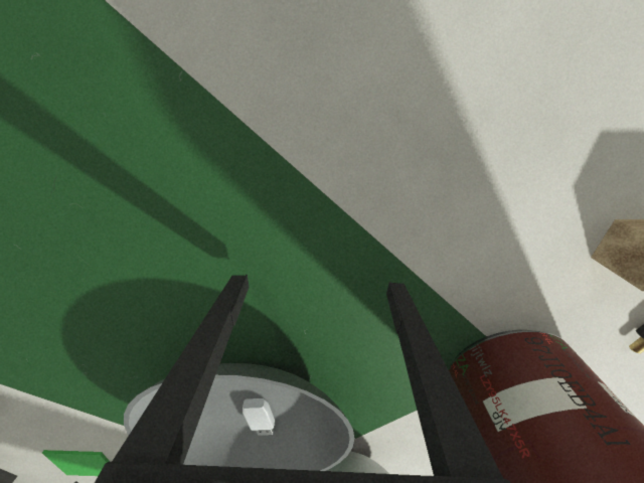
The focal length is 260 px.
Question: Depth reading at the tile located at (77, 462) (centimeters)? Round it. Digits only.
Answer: 25

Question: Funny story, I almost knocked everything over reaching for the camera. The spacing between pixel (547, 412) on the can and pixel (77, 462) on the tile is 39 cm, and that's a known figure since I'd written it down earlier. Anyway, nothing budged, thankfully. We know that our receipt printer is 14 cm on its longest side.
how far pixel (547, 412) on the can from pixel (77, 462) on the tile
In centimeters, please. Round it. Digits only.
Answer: 39

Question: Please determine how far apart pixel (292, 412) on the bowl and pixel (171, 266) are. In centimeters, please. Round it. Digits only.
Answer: 15

